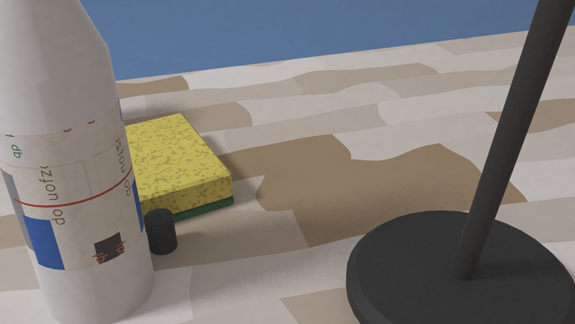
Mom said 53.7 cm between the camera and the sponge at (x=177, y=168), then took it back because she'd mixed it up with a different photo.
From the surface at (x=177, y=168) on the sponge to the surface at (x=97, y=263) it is 11.6 cm.
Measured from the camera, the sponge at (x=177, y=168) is 39.2 cm away.
